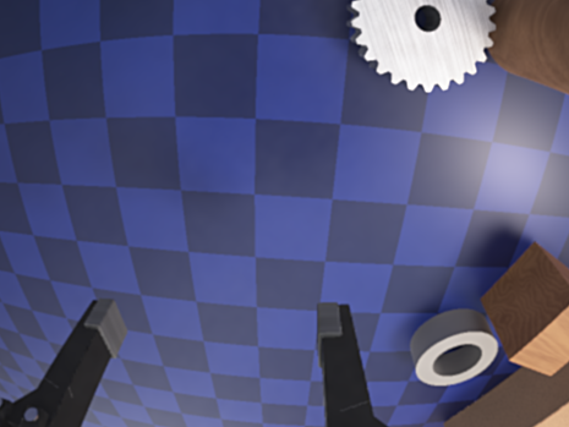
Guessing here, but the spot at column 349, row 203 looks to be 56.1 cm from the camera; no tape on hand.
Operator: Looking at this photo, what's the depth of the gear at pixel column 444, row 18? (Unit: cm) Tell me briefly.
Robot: Estimated at 10.3 cm.
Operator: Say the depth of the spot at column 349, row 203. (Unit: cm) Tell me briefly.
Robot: Depth: 16.2 cm.
